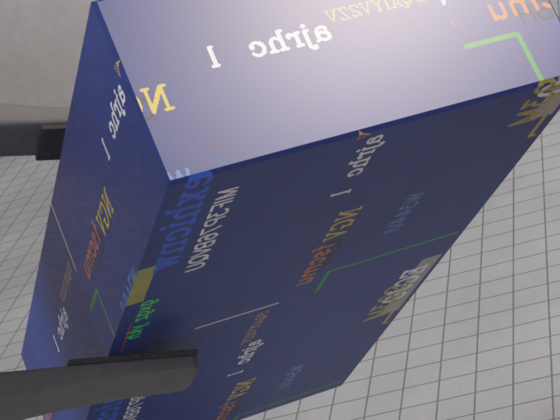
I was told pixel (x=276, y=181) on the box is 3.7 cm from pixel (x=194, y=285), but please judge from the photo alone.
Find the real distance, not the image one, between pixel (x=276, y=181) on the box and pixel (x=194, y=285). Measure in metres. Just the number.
0.046
